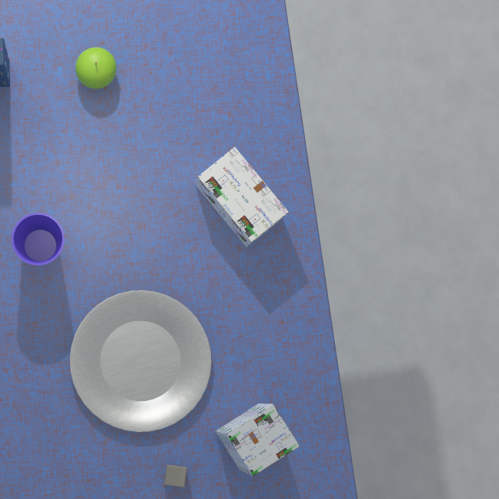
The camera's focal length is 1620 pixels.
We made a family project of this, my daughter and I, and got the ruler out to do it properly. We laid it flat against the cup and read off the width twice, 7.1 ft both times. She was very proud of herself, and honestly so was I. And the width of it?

7.1 ft can't be right. It looks like about 0.3 ft.

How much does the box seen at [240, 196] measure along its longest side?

Maybe 0.4 ft.

